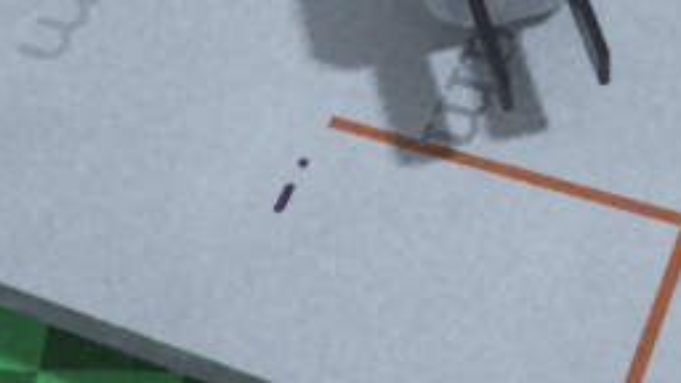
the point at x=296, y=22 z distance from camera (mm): 183
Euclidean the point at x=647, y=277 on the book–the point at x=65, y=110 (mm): 87
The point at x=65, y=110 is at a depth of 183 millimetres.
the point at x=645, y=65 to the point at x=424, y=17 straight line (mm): 32
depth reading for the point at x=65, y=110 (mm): 183
